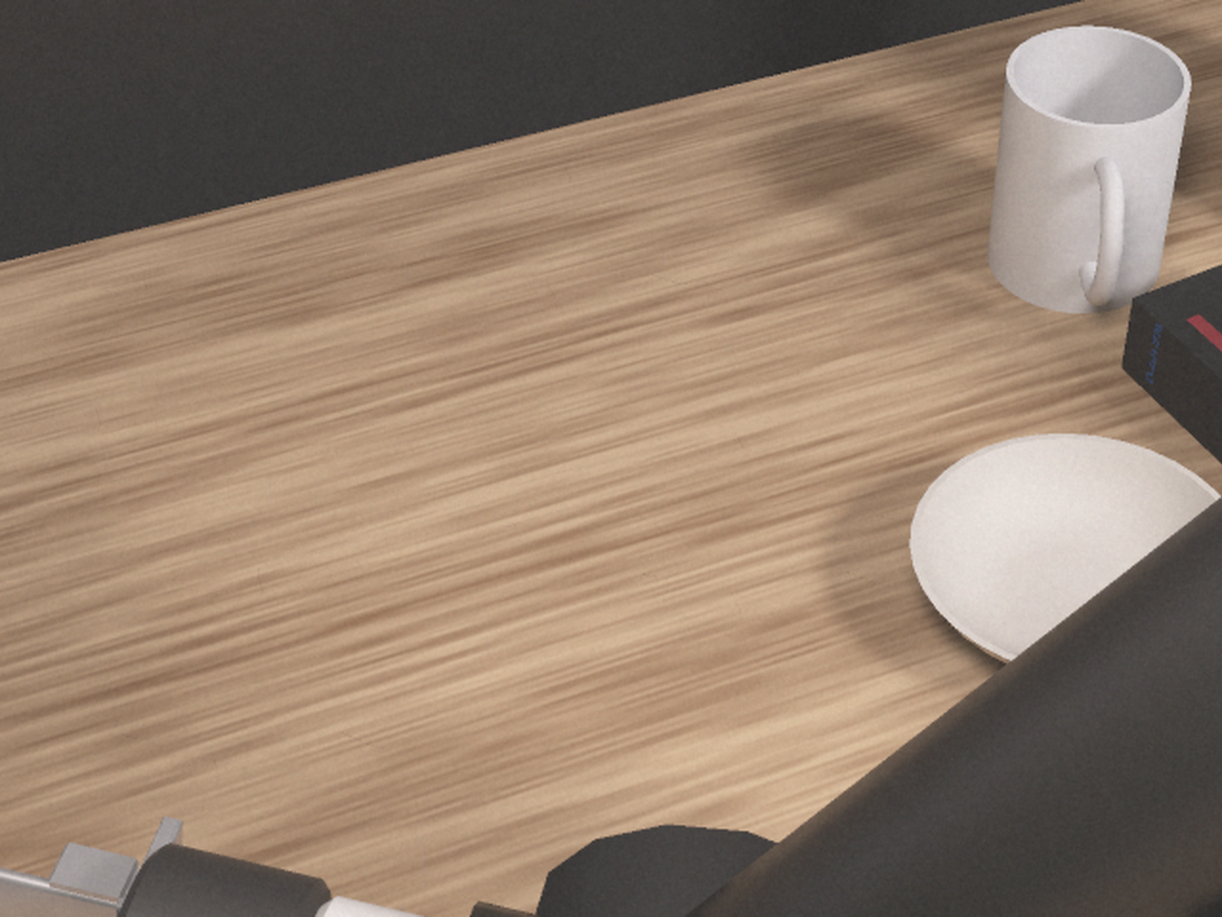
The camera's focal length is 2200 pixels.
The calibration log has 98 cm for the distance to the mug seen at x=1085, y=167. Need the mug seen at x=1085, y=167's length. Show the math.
Depth = 98.0 cm (as stated)
Opposite edges: (1059, 311), (1106, 28)
Apparent size = √((1106 - 1059)² + (311 - 28)²) = 287 px
Actual size = depth × apparent size / focal length = 98.0 × 287 / 2200 = 12.8 cm
